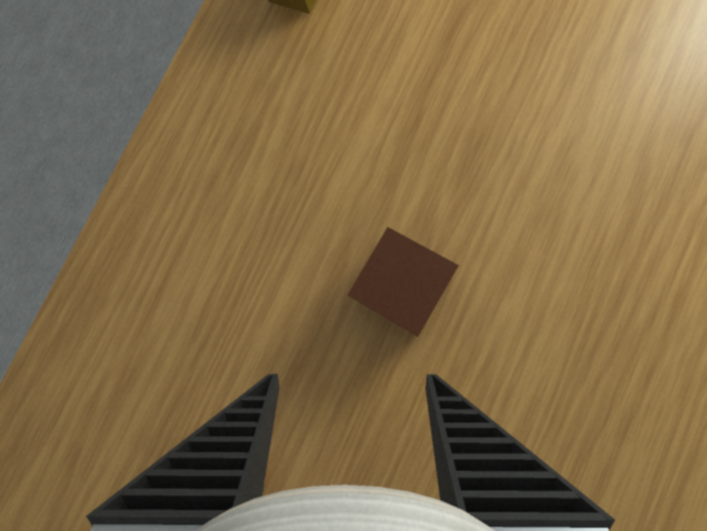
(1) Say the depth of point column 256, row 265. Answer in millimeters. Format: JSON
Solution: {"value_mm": 245}
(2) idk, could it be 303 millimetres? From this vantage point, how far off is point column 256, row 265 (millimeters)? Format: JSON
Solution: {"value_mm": 245}
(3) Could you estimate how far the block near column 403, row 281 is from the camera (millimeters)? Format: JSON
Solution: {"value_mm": 194}
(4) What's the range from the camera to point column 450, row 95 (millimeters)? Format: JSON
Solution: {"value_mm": 244}
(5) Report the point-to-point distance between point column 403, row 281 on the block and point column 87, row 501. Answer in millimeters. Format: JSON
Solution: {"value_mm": 215}
